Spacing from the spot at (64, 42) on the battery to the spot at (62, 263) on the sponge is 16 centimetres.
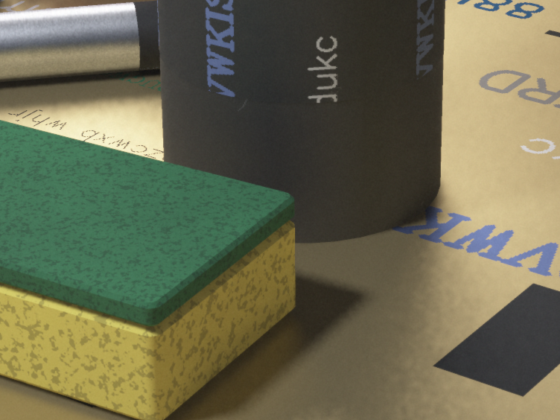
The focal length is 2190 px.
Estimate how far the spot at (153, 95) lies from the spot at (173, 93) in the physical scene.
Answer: I get 7.6 centimetres.
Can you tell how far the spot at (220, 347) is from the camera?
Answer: The camera is 46.7 centimetres from the spot at (220, 347).
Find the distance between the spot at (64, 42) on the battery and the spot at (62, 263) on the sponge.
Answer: The answer is 16 centimetres.
